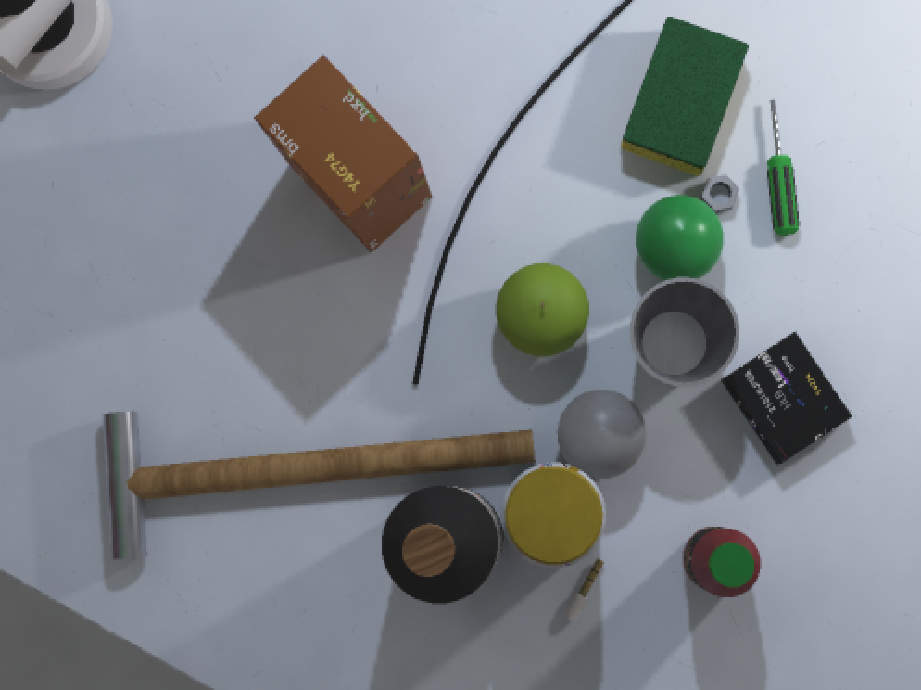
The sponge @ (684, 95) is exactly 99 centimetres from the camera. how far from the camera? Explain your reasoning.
Depth = 99.0 cm (your figure)
There's nothing to calculate: the depth is 99.0 cm.
